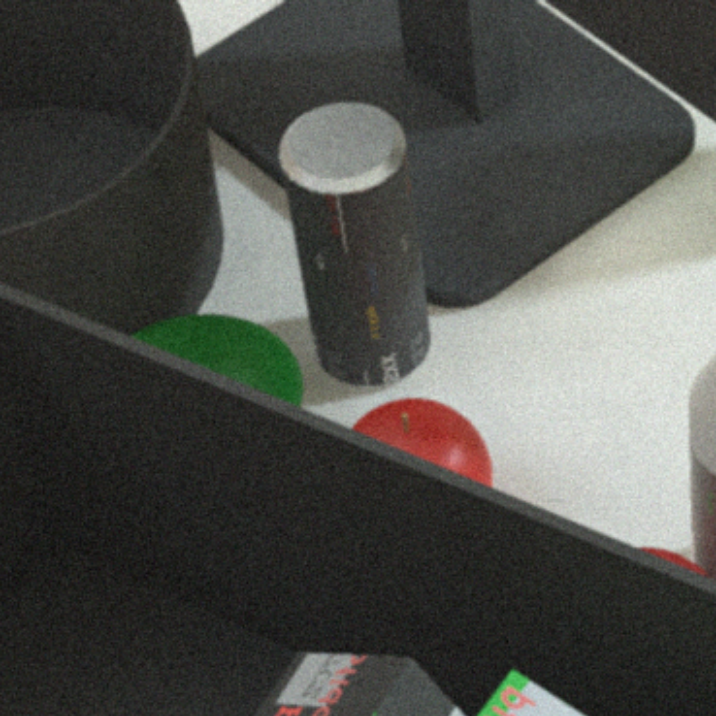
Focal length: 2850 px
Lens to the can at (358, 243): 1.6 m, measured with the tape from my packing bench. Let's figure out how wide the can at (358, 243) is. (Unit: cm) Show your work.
Distance ≈ 160.0 cm (given)
Edge pixels: (297, 255), (415, 234)
Apparent size = sqrt((415 - 297)^2 + (255 - 234)^2) = 120 px
Real size = distance * apparent size / focal length = 160.0 * 120 / 2850 = 6.7 cm
